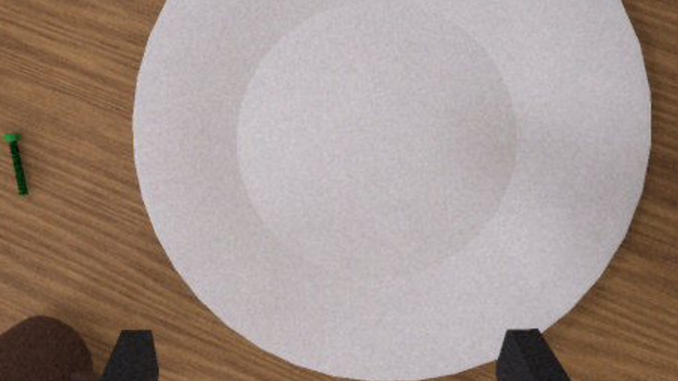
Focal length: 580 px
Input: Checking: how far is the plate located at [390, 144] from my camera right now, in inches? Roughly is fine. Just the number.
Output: 12
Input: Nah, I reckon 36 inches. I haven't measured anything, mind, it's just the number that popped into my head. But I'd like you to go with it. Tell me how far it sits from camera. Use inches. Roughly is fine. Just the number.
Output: 12
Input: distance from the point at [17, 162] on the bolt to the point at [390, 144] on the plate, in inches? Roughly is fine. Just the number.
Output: 9
